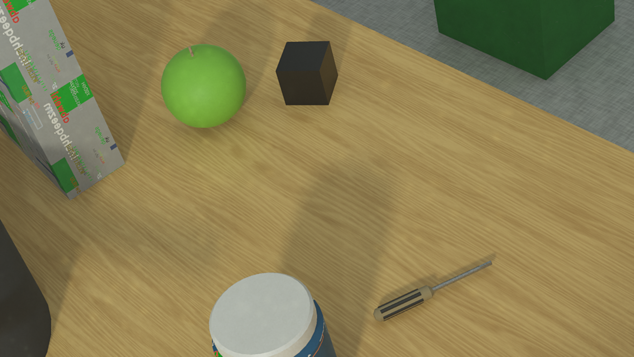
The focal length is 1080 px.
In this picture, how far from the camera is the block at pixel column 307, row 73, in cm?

about 97.9 cm

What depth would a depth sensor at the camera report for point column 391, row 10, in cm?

about 219 cm

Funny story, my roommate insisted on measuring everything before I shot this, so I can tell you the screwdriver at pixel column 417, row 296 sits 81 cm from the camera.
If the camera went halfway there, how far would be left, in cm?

40.5 cm

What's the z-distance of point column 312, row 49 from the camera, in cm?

about 99.7 cm

